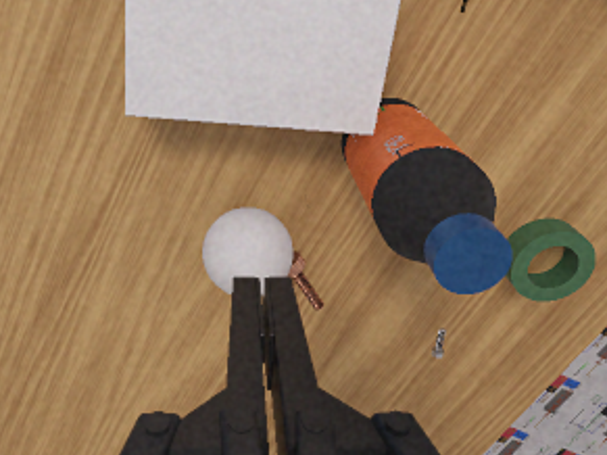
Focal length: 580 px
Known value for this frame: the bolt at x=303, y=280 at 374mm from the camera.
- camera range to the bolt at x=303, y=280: 374mm
